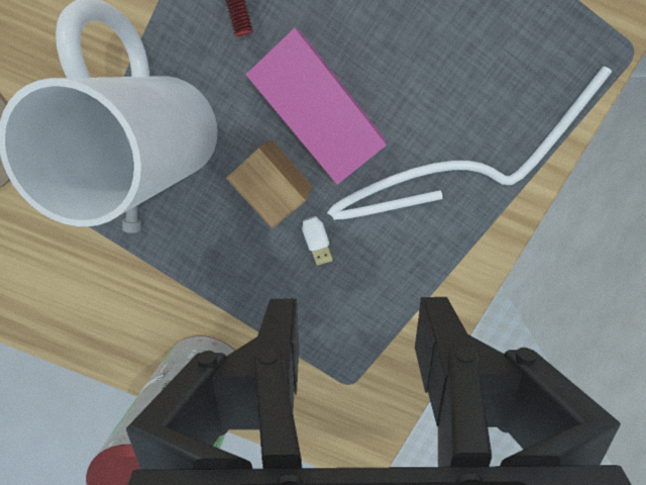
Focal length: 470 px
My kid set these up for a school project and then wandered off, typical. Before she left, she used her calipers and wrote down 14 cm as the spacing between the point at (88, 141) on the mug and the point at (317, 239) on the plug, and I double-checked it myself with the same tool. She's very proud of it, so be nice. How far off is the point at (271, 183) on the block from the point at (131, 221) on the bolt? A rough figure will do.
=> Straight line: 11 cm.
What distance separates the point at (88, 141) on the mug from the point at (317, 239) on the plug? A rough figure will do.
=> It comes to 14 cm.
